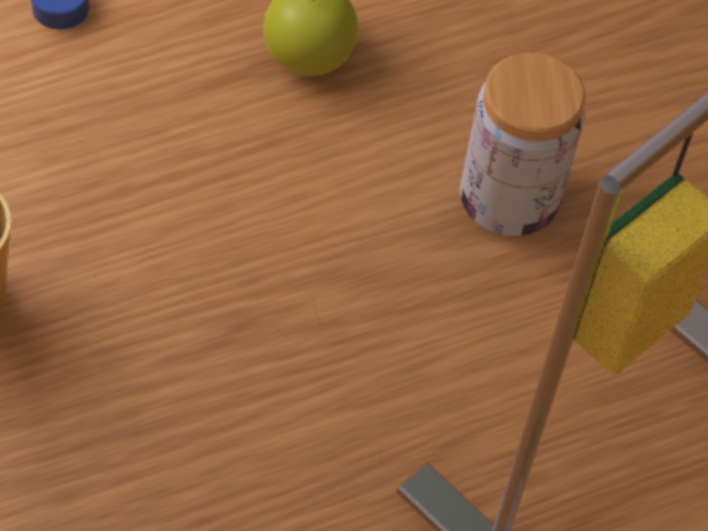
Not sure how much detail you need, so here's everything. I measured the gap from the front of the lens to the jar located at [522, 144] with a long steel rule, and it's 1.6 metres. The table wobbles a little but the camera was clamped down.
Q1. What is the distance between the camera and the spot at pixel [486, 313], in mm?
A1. ~1670 millimetres.

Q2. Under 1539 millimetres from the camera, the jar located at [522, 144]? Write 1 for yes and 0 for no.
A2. 0

